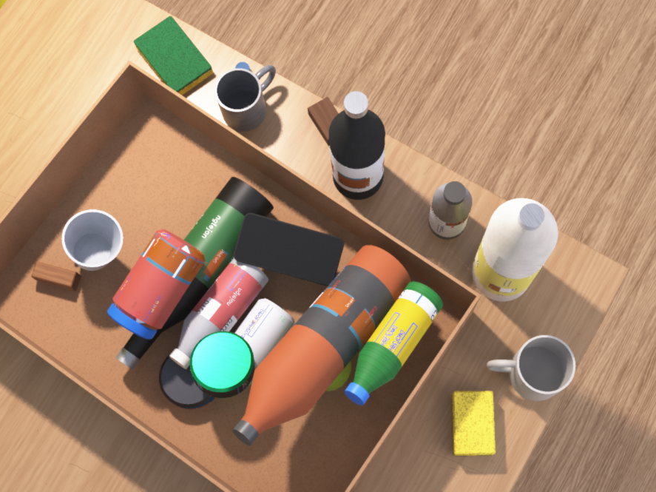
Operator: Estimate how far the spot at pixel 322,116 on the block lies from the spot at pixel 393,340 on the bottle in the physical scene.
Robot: approx. 0.39m
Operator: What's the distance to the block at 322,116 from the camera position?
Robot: approx. 1.66m
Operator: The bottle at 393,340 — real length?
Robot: approx. 0.18m
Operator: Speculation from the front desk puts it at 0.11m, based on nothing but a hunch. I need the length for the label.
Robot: approx. 0.18m
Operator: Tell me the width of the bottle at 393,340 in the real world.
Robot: approx. 0.05m
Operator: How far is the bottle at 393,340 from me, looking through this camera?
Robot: approx. 1.45m
